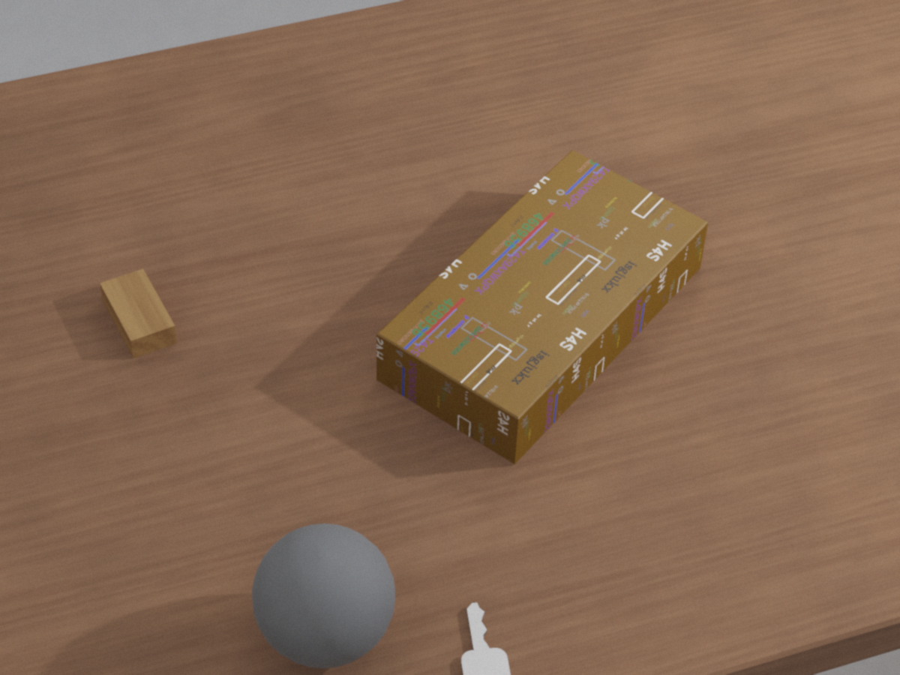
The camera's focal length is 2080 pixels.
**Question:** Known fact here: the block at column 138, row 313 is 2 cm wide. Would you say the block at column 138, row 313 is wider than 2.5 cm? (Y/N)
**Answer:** N

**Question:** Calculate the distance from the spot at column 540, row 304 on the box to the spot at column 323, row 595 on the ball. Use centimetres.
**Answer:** about 16.6 cm

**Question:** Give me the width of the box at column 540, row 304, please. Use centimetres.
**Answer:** about 7.1 cm

